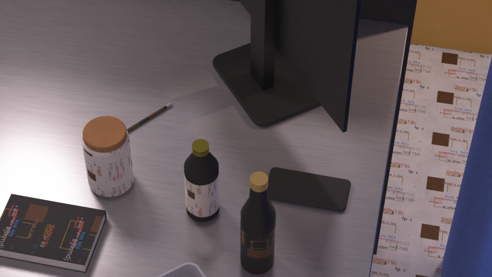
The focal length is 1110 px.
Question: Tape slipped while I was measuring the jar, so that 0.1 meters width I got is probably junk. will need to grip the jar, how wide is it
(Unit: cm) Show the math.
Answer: Depth ~ 201.1 cm
Edges: (84, 159), (130, 153)
Size in the image = sqrt((130 - 84)**2 + (159 - 153)**2) = 46 px
Real size = depth * size in the image / focal length = 201.1 * 46 / 1110 = 8.3 cm
